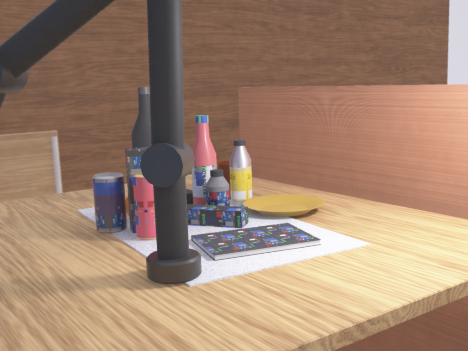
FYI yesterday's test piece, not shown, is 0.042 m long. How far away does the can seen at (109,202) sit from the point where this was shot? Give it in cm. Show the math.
Actual span ≈ 12.9 cm
Edges: (107, 172), (112, 233)
Span in the image = √((112 - 107)² + (233 - 172)²) = 61 px
Focal length ≈ 570 px
Depth = focal length · actual span / span in the image = 570 · 12.9 / 61 = 120.5 cm
